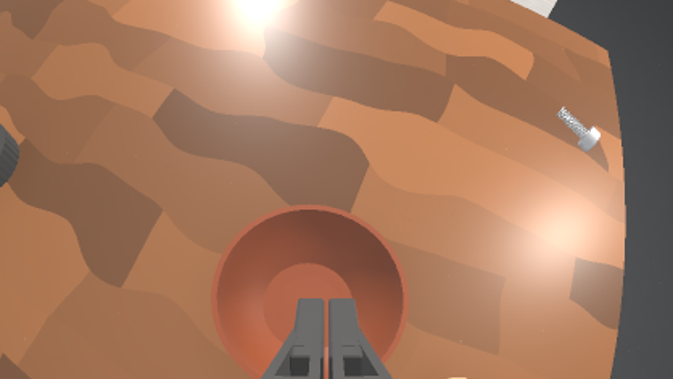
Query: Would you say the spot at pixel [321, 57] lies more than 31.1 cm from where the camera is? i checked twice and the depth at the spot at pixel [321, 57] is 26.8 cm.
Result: no
